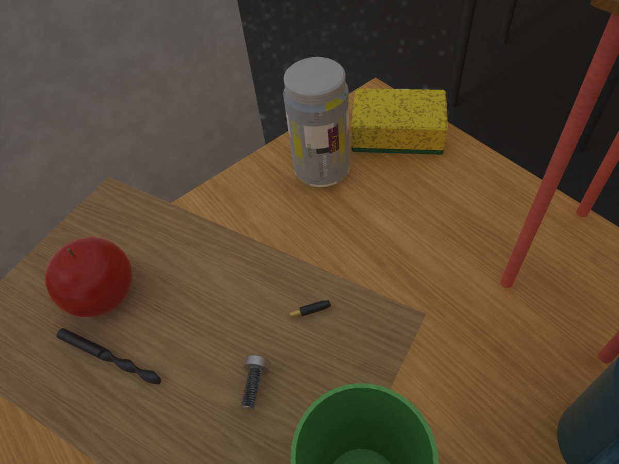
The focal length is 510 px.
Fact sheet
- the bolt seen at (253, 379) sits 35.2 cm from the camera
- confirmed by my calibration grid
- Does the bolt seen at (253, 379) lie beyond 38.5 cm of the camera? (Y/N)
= N
